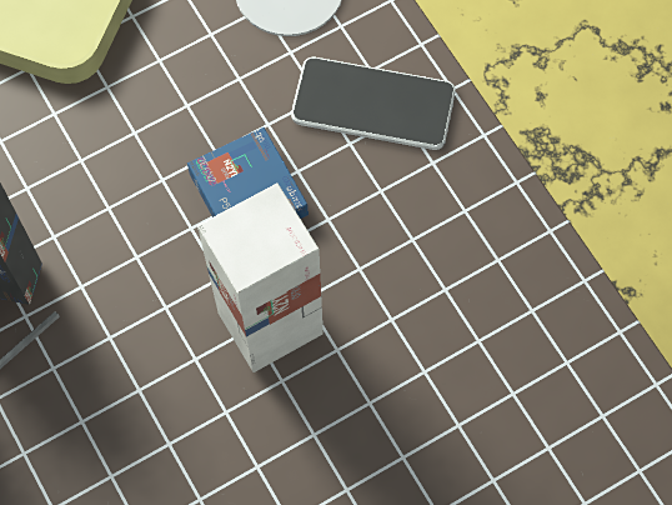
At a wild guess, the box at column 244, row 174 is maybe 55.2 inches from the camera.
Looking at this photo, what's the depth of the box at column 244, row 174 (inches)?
Approx. 53.4 inches

